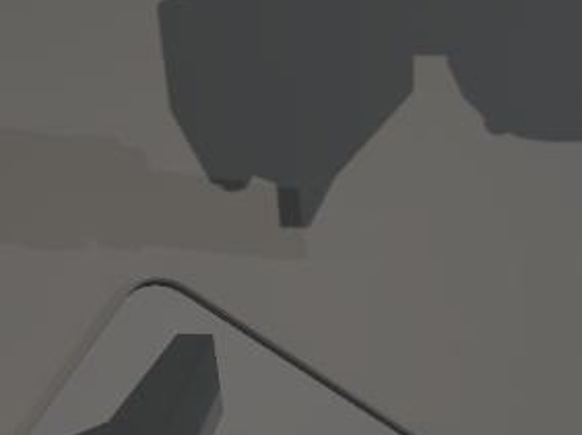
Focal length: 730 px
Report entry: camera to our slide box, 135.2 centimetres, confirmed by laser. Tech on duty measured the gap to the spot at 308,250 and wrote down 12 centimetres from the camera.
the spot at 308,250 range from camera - 12 centimetres
